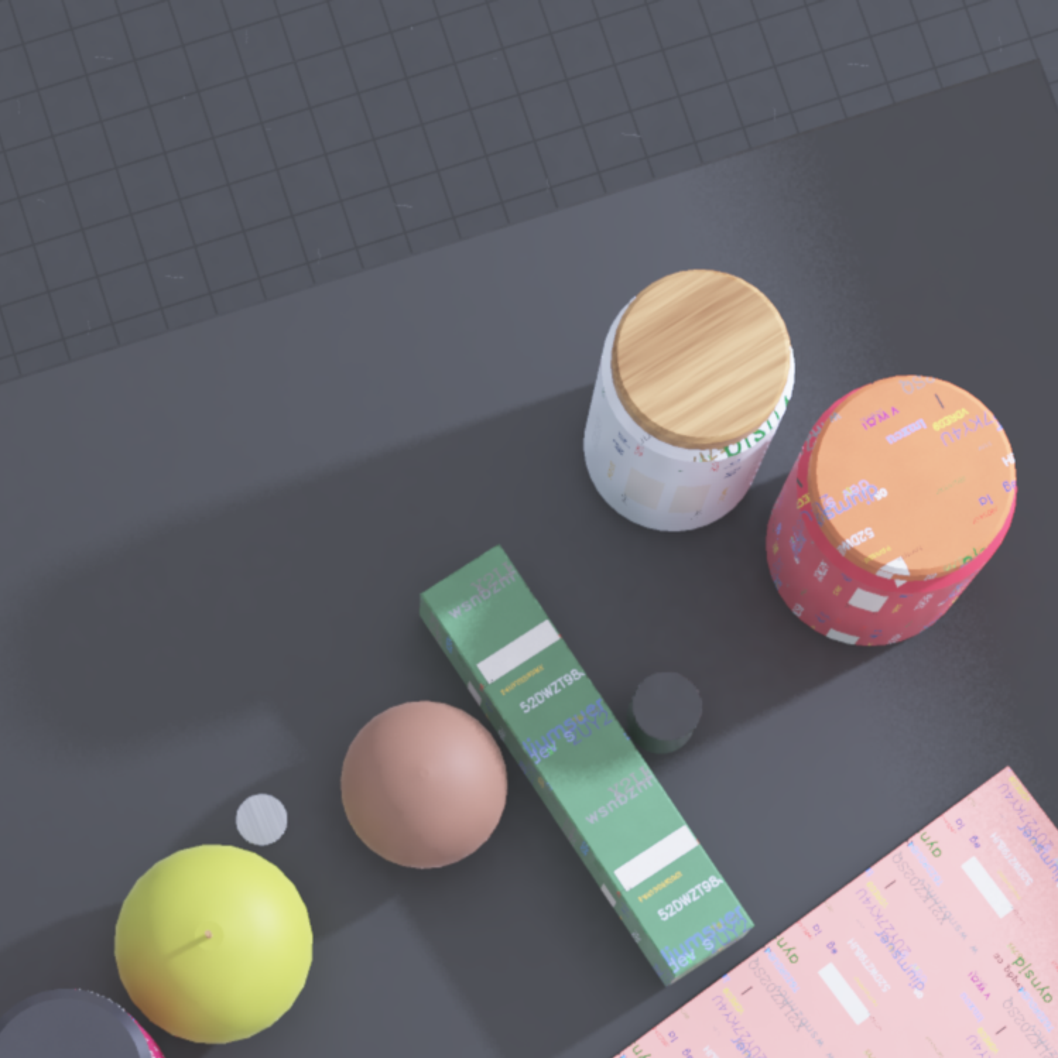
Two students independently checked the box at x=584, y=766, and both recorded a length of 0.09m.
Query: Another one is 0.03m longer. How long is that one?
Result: 0.12m
